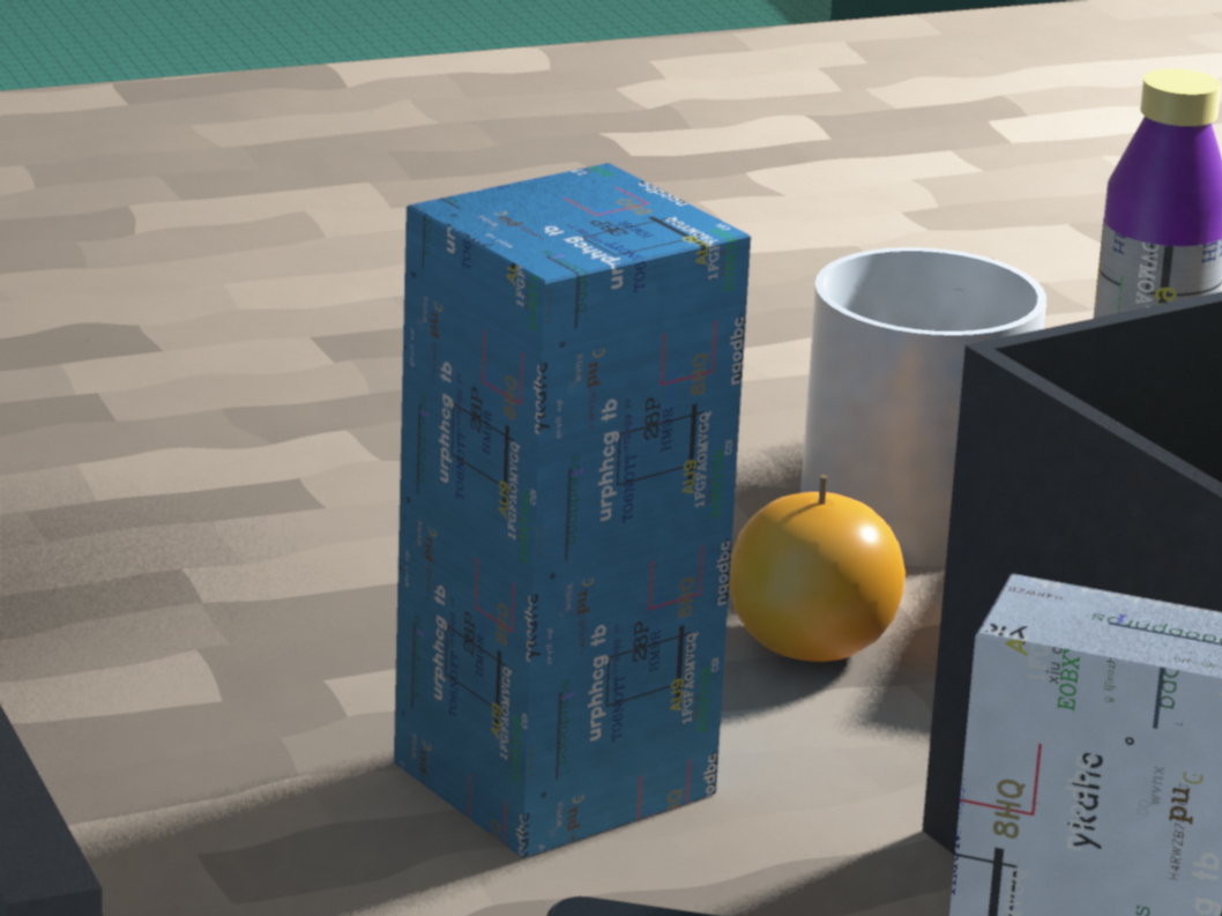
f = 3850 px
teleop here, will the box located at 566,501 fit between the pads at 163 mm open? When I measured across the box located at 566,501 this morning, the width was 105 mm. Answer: Yep.
